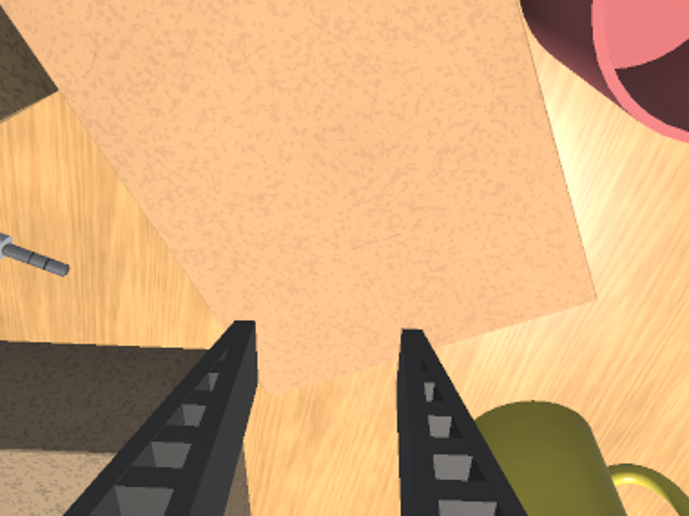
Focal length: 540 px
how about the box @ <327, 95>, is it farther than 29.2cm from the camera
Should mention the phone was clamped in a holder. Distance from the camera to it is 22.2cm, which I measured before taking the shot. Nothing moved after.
No

